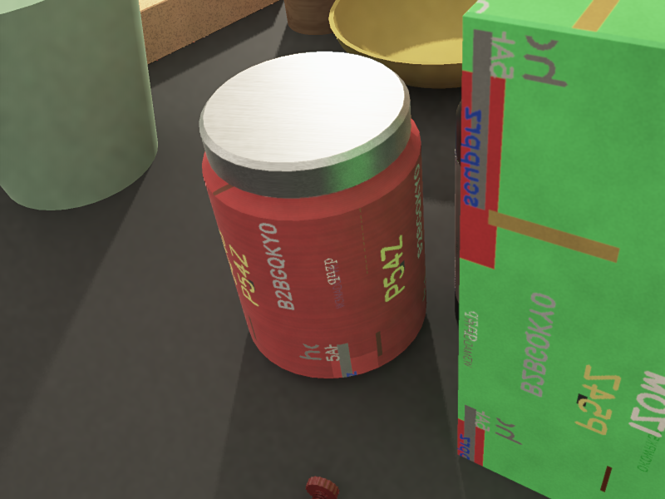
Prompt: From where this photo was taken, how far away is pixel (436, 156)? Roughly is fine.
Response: 41 cm

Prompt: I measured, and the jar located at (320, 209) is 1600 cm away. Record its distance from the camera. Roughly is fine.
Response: I think there's been a mix-up: it looks like 23 cm, not 1600 cm.

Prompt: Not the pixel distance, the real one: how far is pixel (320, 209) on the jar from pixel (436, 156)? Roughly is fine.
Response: 19 cm

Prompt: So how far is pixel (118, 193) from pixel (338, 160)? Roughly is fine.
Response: 23 cm

